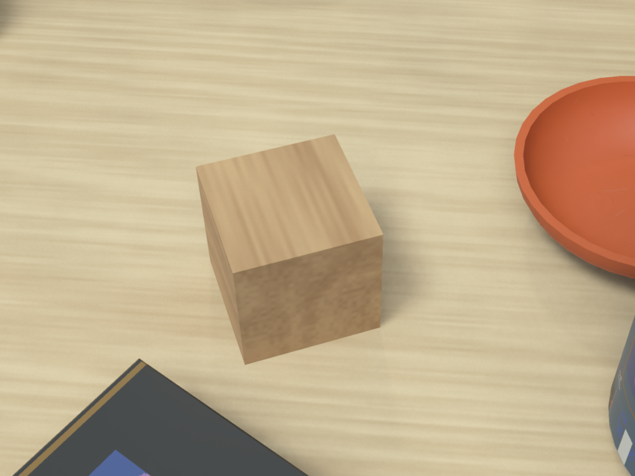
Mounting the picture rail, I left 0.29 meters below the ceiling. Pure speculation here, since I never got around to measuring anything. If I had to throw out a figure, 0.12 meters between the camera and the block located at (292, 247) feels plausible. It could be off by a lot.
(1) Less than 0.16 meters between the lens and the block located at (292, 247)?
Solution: no
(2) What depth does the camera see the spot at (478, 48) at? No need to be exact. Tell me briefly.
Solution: The distance from the camera to the spot at (478, 48) is 0.42 meters.
